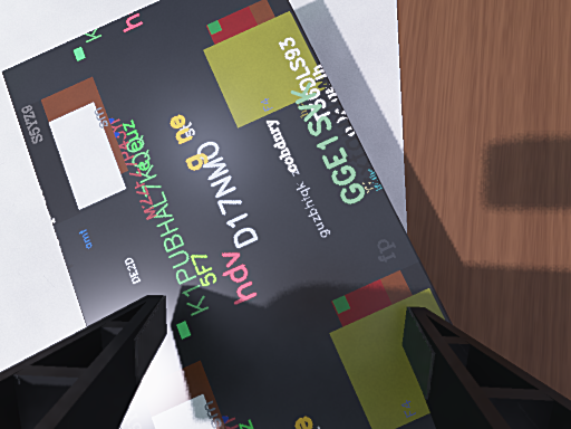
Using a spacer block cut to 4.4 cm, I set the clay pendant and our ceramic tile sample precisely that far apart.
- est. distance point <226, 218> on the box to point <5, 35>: 18.1 cm.
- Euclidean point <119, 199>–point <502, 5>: 20.2 cm.
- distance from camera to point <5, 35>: 22.9 cm.
